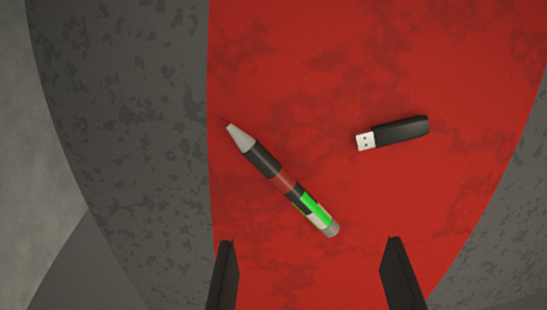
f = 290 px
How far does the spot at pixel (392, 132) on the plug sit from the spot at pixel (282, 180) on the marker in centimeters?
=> 8 centimeters
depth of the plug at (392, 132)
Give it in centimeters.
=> 18 centimeters
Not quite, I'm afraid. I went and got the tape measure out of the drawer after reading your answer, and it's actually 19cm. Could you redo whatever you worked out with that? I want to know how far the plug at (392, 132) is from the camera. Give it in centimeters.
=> 19 centimeters
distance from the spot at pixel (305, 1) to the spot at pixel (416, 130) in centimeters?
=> 11.4 centimeters
